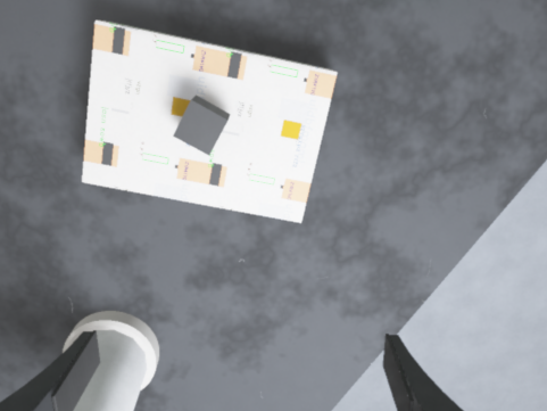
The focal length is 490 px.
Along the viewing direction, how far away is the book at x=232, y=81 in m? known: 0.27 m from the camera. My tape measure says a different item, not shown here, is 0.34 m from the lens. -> 0.27 m
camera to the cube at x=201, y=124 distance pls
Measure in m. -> 0.256 m
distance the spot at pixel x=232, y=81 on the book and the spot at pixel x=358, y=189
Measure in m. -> 0.109 m
